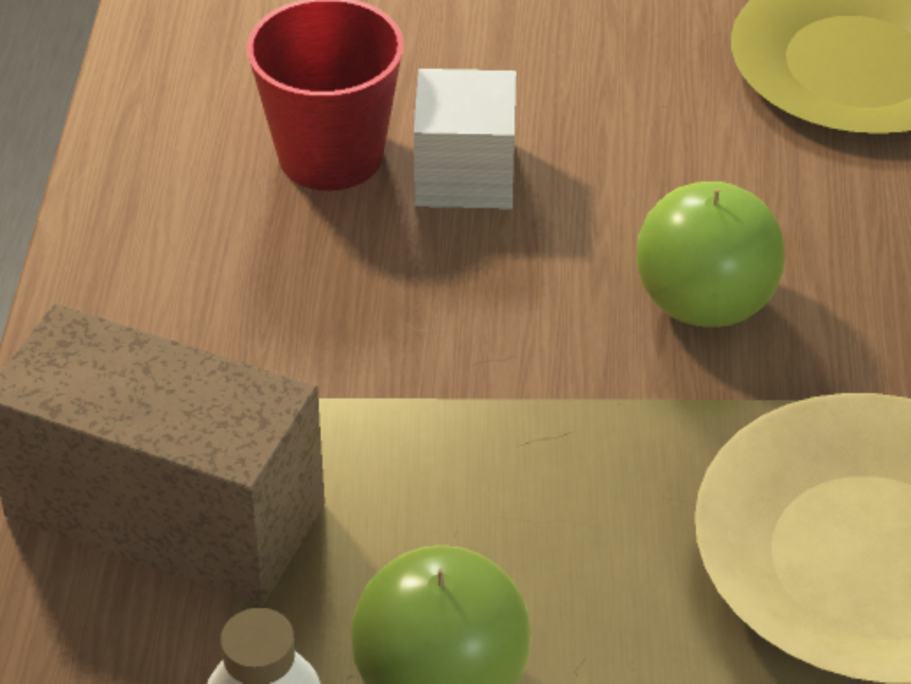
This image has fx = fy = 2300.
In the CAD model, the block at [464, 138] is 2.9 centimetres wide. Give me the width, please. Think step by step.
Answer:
Physical span ≈ 2.9 cm (your figure)
No estimate is needed, so the answer is 2.9 cm.
